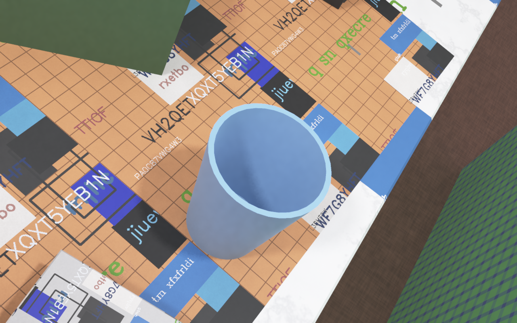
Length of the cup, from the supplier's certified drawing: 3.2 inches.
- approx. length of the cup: 3.2 inches.
